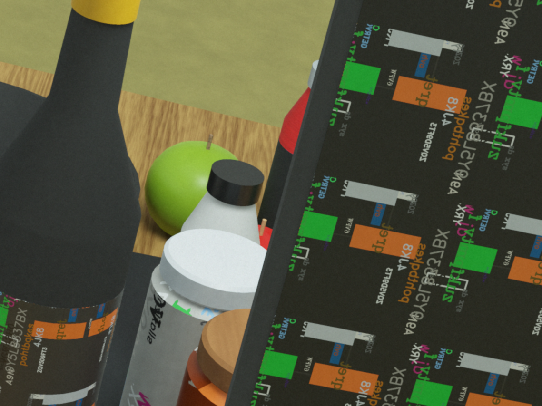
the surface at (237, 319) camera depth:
106.9 cm
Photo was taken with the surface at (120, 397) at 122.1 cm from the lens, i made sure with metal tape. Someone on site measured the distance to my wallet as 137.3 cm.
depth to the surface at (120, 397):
122.1 cm
